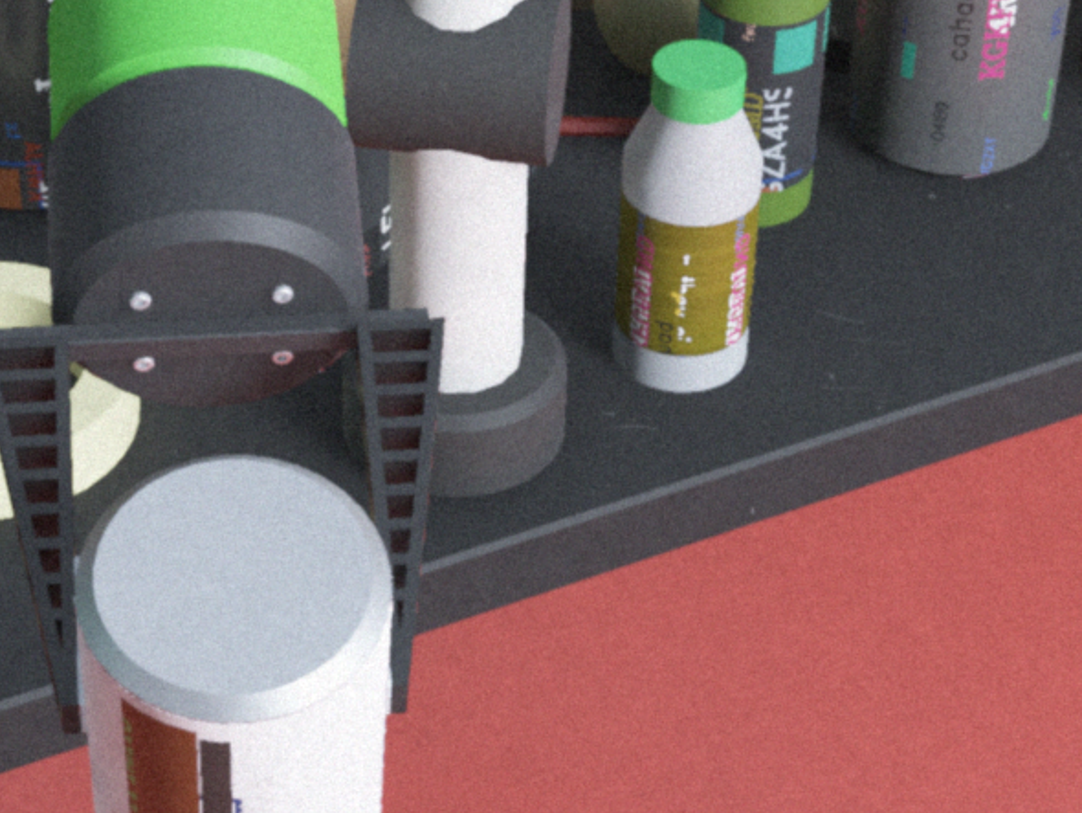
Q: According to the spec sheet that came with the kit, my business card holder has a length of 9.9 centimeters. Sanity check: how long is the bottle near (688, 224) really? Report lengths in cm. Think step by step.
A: Distance from the camera ≈ 107.5 cm
Endpoints: (677, 390), (700, 41)
Size in the image = √((700 − 677)² + (390 − 41)²) = 350 px
Focal length ≈ 3240 px
Real size = distance from the camera × size in the image / focal length = 107.5 × 350 / 3240 = 11.6 cm
